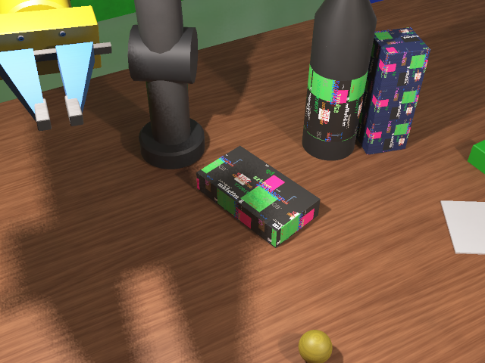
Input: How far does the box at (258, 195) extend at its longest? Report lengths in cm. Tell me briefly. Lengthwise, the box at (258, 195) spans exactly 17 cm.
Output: 17 cm end to end.
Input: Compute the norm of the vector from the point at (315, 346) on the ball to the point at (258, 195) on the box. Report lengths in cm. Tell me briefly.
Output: 25.6 cm
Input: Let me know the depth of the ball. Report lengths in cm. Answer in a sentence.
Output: The camera is 69.1 cm from the ball.
